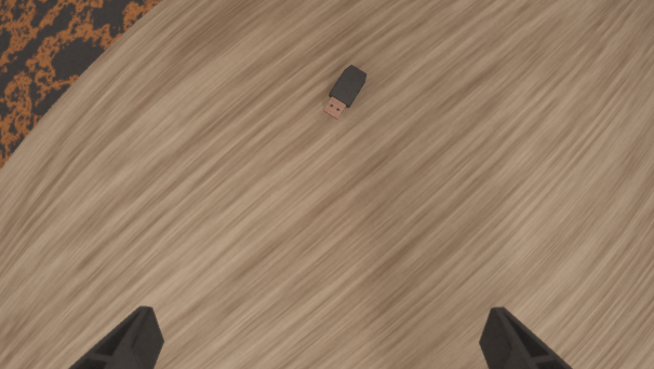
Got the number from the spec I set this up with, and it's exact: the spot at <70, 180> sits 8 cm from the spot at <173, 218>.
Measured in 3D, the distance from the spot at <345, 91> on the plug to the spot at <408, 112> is 4 cm.
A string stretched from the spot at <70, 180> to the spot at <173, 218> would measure 8 cm.
